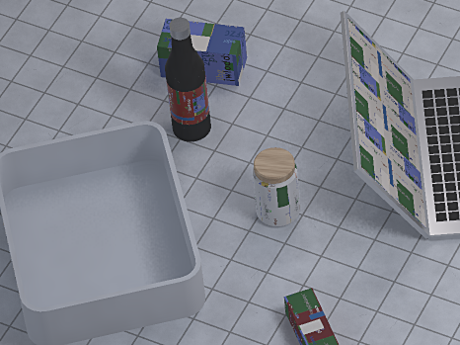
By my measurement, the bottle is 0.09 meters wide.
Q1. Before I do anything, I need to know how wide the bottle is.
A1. 0.09 meters

